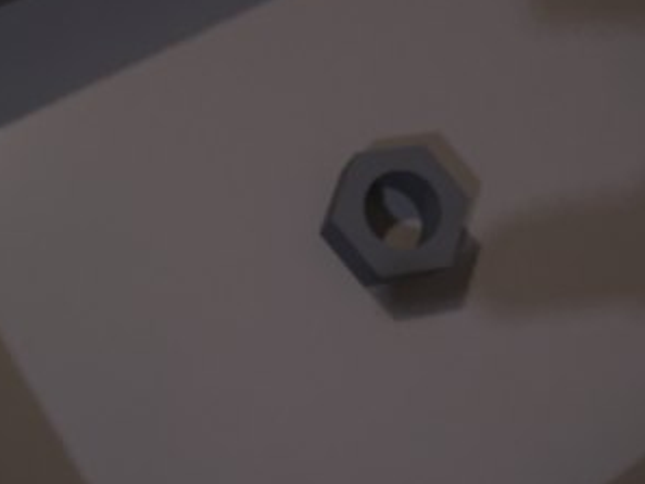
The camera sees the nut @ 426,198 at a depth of 27 cm.
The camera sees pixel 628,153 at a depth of 30.1 cm.
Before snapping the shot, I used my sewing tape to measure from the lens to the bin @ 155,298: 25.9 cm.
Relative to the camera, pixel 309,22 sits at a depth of 28.7 cm.
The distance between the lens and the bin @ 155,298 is 25.9 cm.
